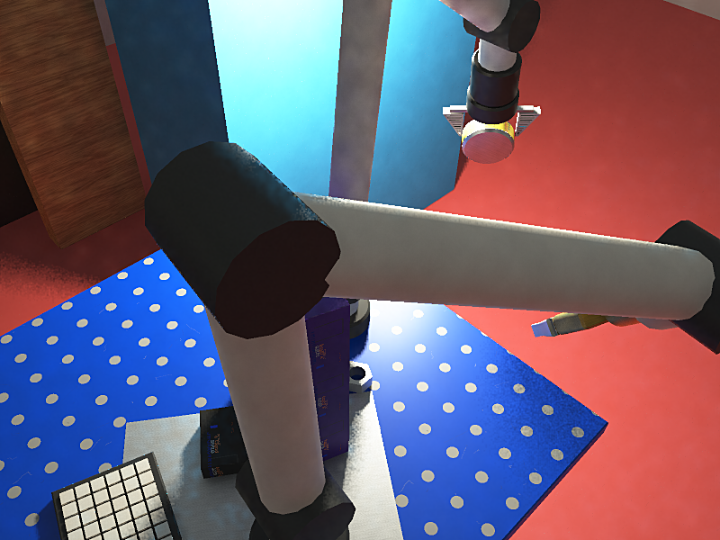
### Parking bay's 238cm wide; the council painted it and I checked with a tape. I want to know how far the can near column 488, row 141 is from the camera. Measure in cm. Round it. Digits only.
109

